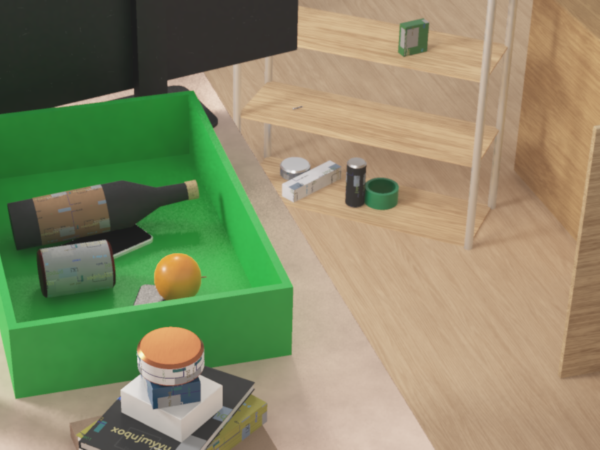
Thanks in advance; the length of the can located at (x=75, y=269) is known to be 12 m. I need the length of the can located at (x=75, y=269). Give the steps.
12 m can't be right, so I'll go by the picture.
Depth ≈ 235.3 cm
Edges: (38, 274), (114, 263)
Apparent size = √((114 - 38)² + (274 - 263)²) = 77 px
Focal length ≈ 1580 px
True size = depth × apparent size / focal length = 235.3 × 77 / 1580 = 11.5 cm
